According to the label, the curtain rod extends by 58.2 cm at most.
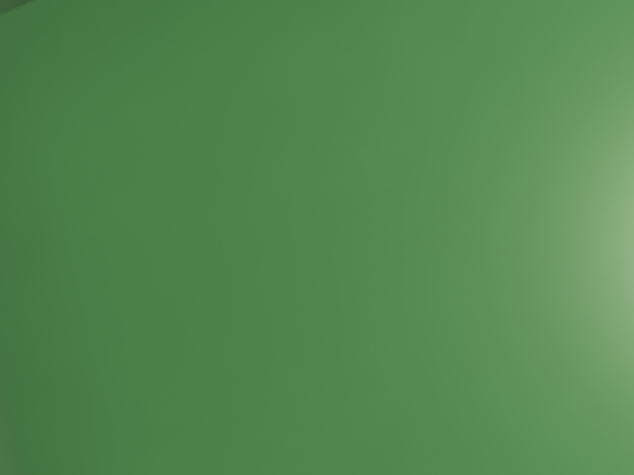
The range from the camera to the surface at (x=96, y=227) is 28 cm.
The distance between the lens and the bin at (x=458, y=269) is 28.2 cm.
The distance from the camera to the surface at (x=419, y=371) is 28.1 cm.
